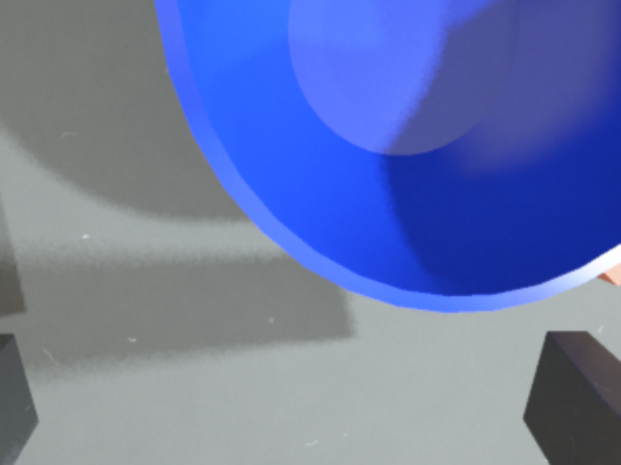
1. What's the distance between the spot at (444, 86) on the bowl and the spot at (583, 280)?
about 53mm
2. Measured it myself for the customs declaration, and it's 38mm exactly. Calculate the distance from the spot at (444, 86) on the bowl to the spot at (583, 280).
38mm
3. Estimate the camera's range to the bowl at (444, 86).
about 83mm
